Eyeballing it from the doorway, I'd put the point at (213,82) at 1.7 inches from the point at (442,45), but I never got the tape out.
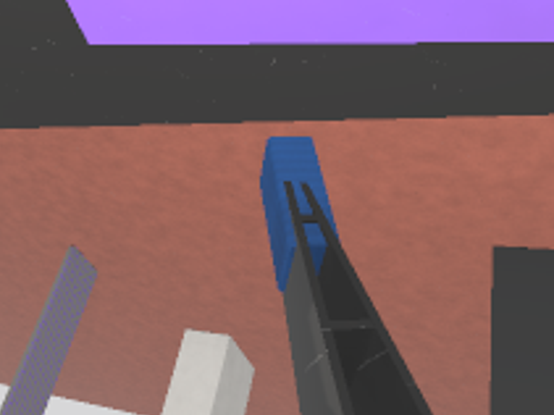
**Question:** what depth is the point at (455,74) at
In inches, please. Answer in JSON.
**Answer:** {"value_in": 19.5}

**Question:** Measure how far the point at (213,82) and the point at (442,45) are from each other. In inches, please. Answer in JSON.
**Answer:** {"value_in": 7}

